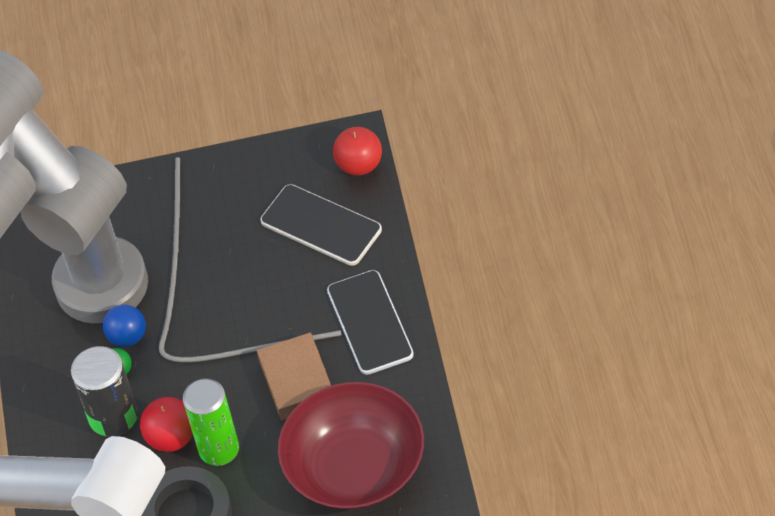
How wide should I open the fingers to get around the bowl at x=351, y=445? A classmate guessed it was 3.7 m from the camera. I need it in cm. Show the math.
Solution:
Distance from the camera: about 320.8 cm
Endpoints: (278, 445), (423, 445)
Span in pixels = 423 - 278 = 145 px
Focal length: about 2530 px
Physical span = distance from the camera * span in pixels / focal length = 320.8 * 145 / 2530 = 18.4 cm
